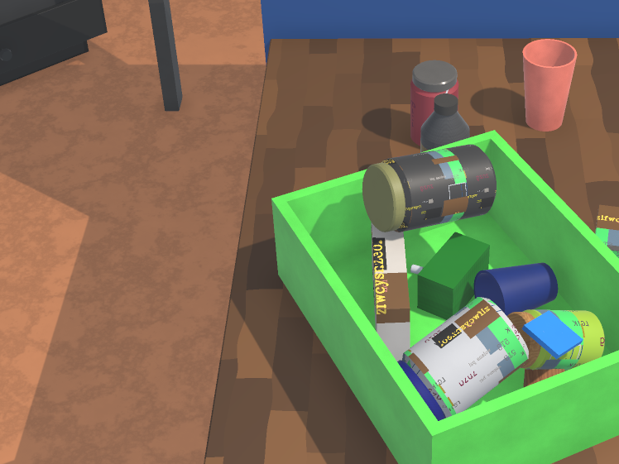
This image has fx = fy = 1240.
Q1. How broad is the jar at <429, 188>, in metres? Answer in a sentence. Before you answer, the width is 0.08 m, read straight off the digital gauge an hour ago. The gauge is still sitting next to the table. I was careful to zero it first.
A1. I'll go with the given 0.08 m.

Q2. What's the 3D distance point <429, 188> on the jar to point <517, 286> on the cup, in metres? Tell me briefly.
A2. Straight line: 0.15 m.

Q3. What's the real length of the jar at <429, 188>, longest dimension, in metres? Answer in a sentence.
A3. It's 0.15 m long.

